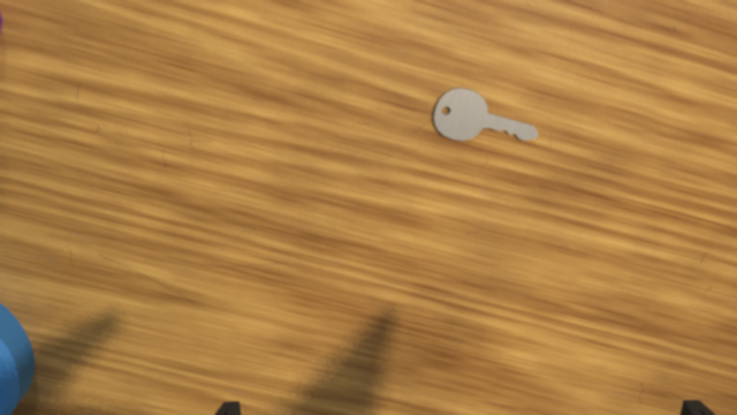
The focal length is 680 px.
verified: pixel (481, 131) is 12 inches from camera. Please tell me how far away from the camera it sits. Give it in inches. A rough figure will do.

12 inches

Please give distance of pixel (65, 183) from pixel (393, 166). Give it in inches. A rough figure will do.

6 inches

